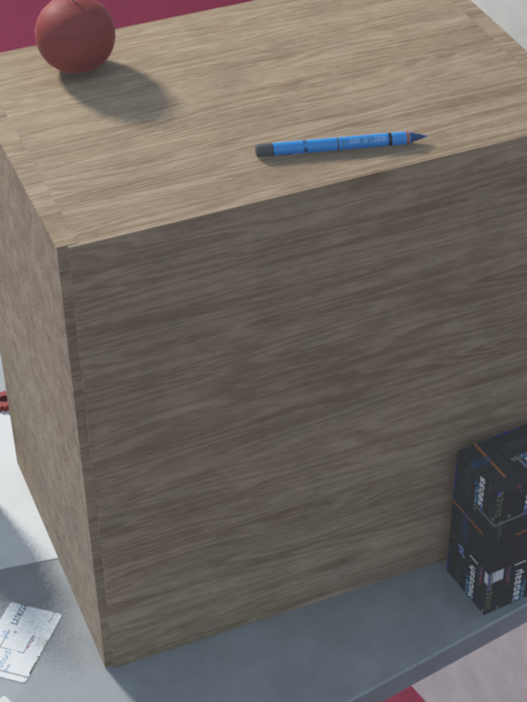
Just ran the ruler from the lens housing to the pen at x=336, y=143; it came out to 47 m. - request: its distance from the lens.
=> That 47 m doesn't fit this picture. I'd estimate 1.26 m.
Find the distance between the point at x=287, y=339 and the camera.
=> 1.31 m
